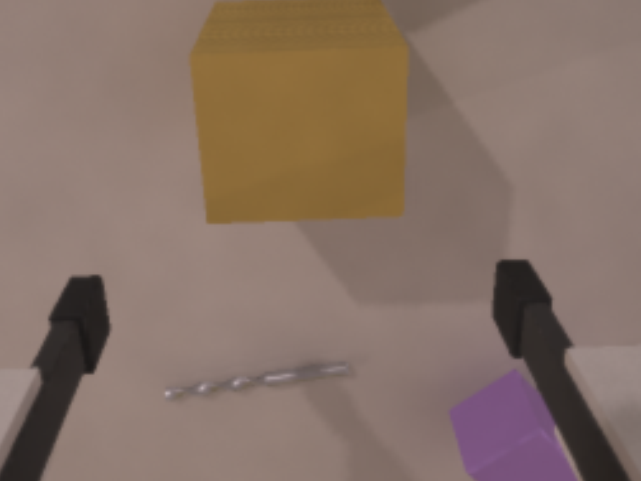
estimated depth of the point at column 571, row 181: 231 millimetres
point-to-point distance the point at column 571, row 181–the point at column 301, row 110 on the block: 117 millimetres
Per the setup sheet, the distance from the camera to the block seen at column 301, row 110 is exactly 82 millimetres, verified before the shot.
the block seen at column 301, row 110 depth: 82 millimetres
